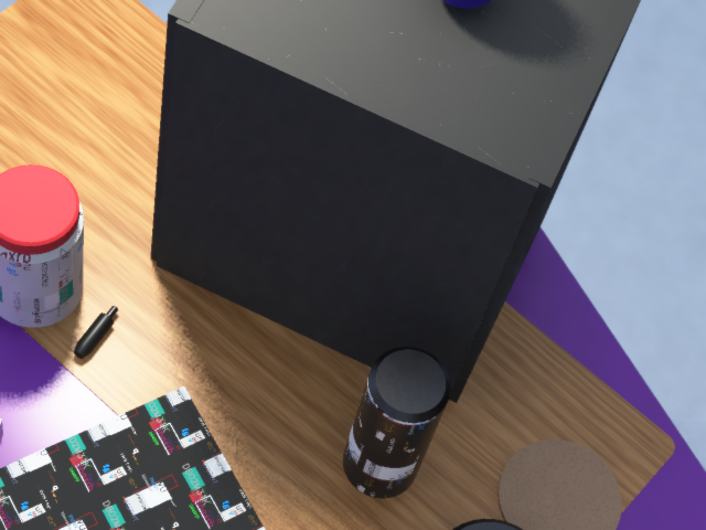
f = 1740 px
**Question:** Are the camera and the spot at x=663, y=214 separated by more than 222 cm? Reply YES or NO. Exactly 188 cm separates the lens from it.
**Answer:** NO

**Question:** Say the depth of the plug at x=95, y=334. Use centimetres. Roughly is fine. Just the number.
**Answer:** 99

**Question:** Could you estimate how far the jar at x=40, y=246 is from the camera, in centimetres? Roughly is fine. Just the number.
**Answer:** 92

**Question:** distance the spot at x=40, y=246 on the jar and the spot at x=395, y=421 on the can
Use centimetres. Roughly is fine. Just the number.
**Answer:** 21

